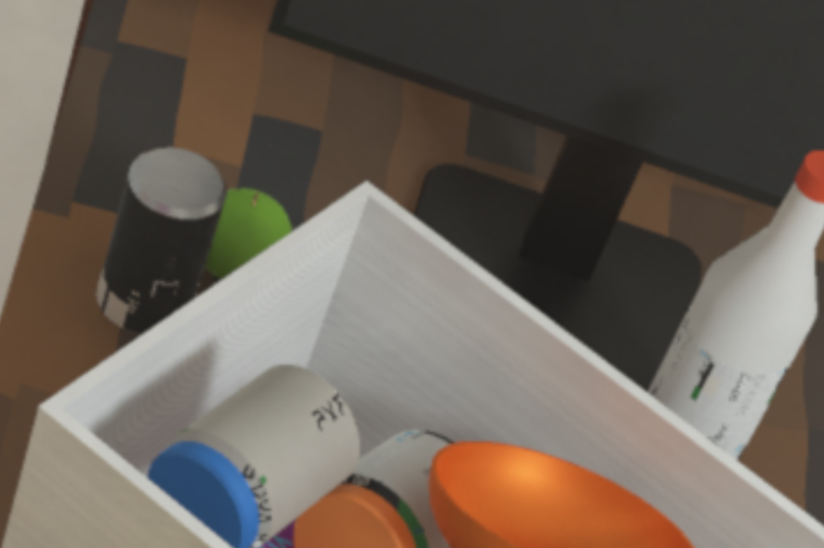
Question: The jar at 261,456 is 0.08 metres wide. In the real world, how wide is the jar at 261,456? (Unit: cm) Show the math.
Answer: Real size = 8.0 cm (as stated)
So the width is 8.0 cm.
